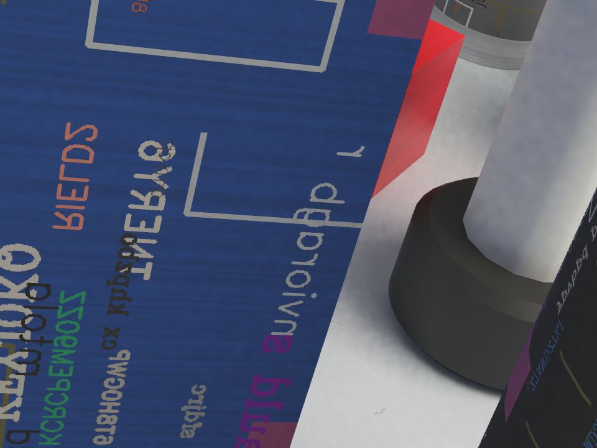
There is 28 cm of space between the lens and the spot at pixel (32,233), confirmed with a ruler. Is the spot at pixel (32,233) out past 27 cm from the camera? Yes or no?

Yes

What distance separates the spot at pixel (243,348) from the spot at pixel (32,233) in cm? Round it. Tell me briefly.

7 cm

